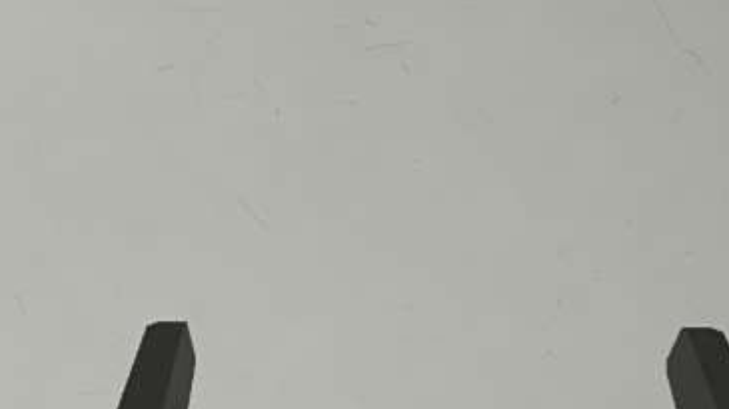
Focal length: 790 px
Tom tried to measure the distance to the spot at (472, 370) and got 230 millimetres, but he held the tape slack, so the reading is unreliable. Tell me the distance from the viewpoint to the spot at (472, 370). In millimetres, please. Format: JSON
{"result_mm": 287}
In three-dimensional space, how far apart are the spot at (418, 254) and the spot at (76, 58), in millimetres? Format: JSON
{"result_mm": 111}
